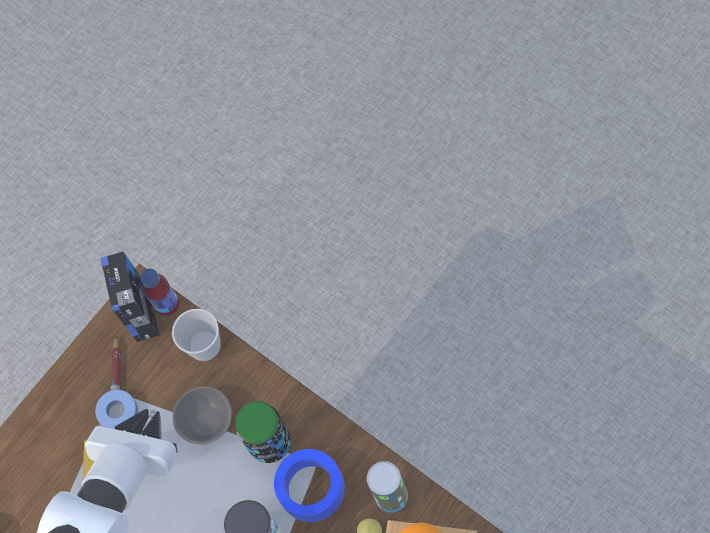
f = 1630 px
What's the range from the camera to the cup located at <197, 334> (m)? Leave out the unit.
2.77
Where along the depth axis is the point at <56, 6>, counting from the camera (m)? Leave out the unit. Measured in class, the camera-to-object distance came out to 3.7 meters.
3.7
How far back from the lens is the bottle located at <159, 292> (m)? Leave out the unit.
2.63
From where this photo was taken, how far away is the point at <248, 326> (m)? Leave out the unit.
3.37
